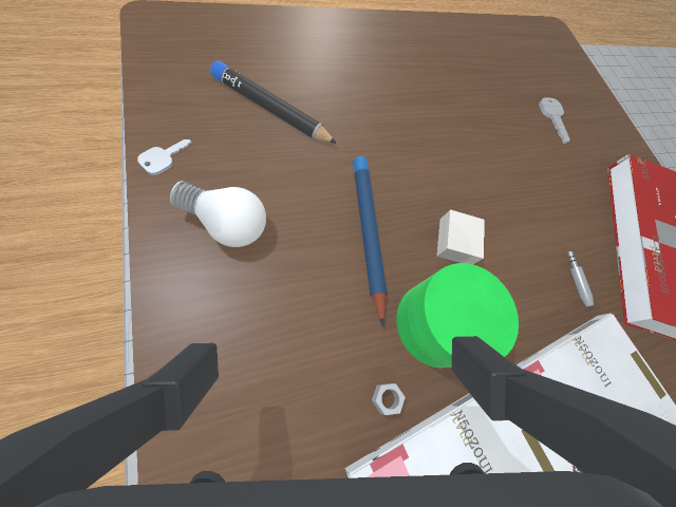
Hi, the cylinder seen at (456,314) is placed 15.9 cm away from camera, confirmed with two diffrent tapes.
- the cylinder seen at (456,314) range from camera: 15.9 cm.
